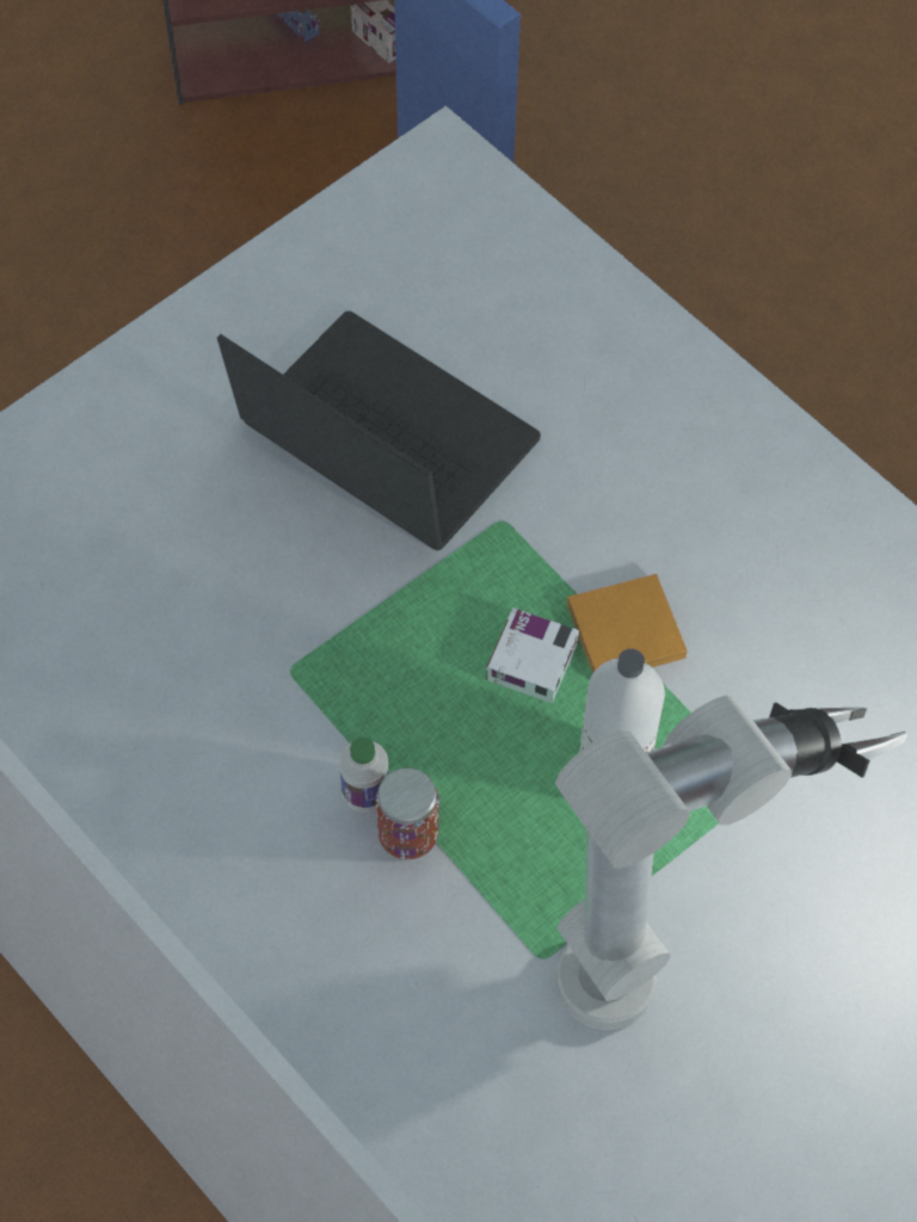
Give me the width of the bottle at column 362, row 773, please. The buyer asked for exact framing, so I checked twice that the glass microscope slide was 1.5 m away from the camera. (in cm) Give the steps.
Distance ~ 260.2 cm
Endpoints: (340, 775), (386, 775)
Span in the image = 386 - 340 = 46 px
Focal length ~ 2170 px
Real span = distance * span in the image / focal length = 260.2 * 46 / 2170 = 5.5 cm
